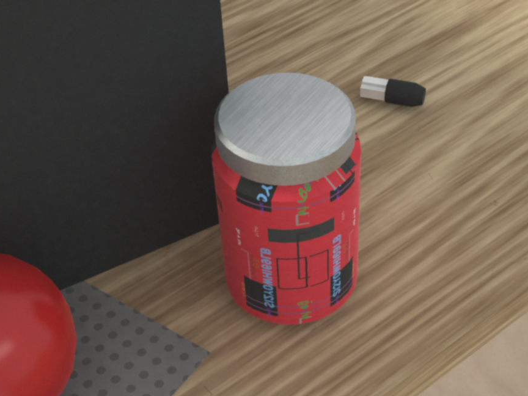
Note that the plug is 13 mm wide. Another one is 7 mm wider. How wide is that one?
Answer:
20 mm
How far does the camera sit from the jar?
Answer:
409 mm
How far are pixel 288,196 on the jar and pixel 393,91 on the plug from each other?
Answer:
184 mm
